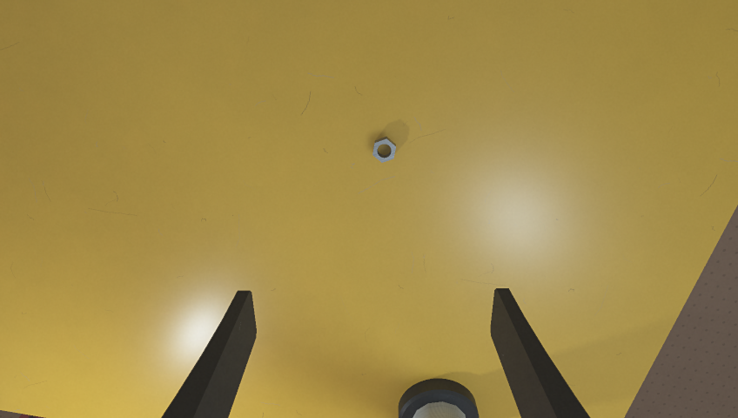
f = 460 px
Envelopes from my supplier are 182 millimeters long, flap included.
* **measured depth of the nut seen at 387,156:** 413 millimeters.
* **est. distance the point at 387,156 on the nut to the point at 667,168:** 255 millimeters.
